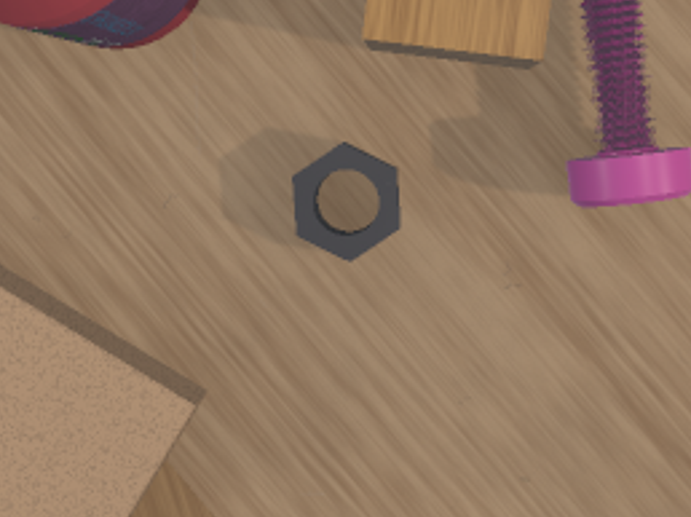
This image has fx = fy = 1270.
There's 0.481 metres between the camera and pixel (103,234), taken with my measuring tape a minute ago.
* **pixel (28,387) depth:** 0.46 metres
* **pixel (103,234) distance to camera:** 0.481 metres
